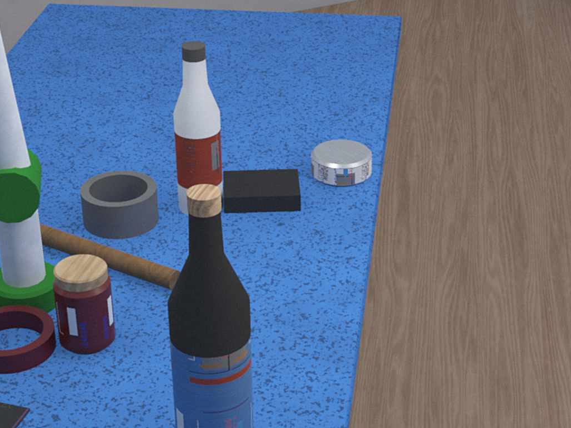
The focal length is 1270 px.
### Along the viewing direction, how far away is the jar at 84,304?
roughly 1.372 m

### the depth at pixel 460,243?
roughly 3.042 m

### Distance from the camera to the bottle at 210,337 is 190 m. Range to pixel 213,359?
roughly 1.153 m

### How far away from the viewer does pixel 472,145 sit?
roughly 3.494 m

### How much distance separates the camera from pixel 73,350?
roughly 1.405 m

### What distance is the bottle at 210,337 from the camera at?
That 190 m doesn't fit this picture. I'd estimate 1.141 m.

